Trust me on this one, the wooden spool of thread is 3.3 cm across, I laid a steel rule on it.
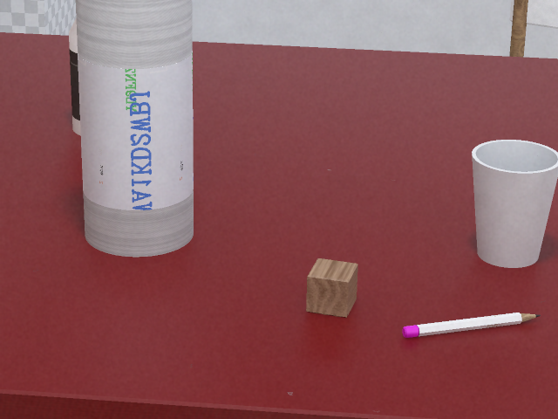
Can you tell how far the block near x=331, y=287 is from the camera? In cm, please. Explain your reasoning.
Actual size ≈ 3.8 cm
Edge pixels: (307, 284), (356, 291)
Apparent size = √((356 - 307)² + (291 - 284)²) = 49 px
Focal length ≈ 1480 px
Depth = focal length · actual size / apparent size = 1480 · 3.8 / 49 = 114.8 cm
